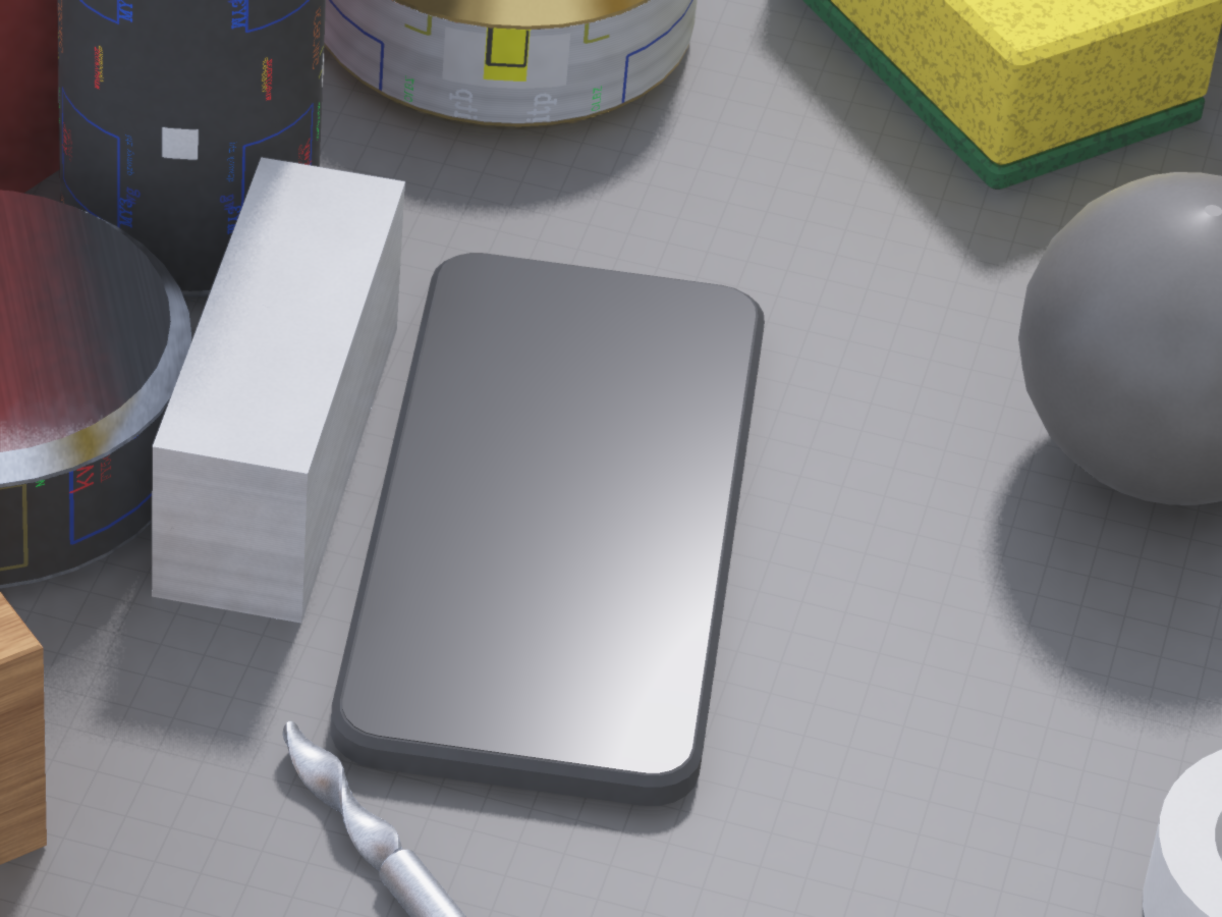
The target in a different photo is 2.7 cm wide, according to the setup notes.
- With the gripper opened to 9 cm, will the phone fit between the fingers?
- yes
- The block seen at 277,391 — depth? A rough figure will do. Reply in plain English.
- The z-distance from the camera to the block seen at 277,391 is 83 cm.
